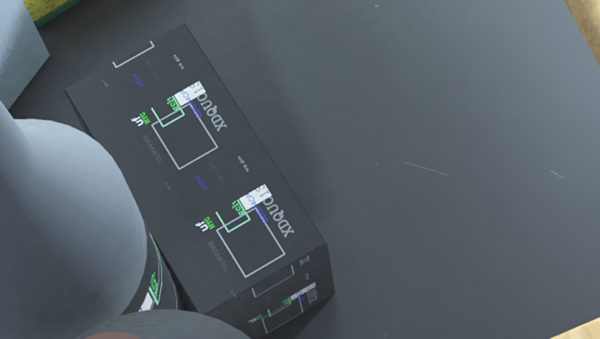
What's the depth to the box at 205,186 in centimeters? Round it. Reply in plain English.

The distance from the camera to the box at 205,186 is 68 cm.

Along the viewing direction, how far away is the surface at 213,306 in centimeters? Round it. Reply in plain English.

The distance between the lens and the surface at 213,306 is 66 cm.

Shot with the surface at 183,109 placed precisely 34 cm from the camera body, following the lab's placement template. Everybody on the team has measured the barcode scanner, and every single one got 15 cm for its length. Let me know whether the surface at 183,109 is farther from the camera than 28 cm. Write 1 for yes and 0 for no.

1

